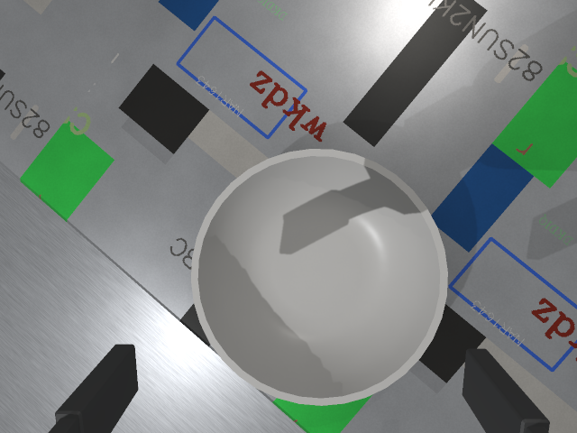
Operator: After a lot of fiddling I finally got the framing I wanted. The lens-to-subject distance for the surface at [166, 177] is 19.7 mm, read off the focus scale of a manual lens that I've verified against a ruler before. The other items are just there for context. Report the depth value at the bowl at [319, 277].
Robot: 18.6 centimeters
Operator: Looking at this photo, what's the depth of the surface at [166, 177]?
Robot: It looks closer to 19.7 centimeters, so I'd double-check that 19.7 mm.
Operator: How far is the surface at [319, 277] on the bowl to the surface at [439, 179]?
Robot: 7.2 centimeters
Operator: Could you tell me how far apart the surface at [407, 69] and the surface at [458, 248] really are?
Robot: 8.6 centimeters
